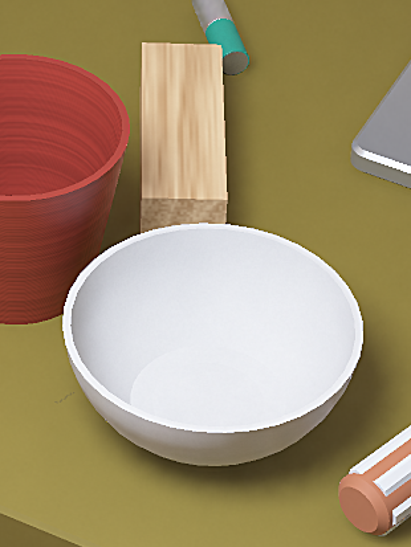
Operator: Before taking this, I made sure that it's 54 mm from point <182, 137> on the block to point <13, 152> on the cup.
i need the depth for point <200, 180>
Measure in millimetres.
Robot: Depth: 754 mm.
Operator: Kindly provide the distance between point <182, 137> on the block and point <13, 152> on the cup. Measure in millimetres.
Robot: I get 54 mm.
